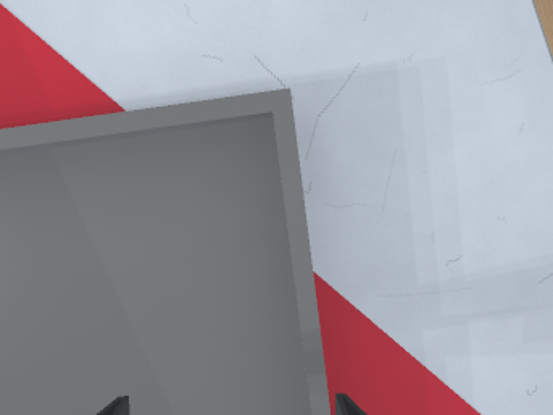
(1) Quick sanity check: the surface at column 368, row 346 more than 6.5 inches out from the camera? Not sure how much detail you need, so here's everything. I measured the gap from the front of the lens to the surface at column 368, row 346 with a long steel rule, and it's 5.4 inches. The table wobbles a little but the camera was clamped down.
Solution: No
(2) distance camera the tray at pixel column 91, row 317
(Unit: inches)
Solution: 5.3 inches
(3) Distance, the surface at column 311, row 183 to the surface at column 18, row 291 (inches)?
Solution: 3.6 inches
